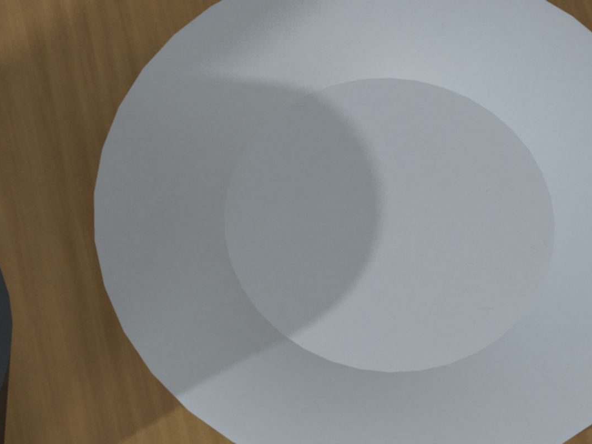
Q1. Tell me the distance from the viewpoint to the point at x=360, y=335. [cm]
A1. 50.7 centimeters

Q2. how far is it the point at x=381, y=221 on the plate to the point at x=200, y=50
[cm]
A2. 7.8 centimeters

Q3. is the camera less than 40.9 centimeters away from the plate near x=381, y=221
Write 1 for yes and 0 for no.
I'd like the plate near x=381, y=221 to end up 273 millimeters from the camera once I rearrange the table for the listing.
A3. 0

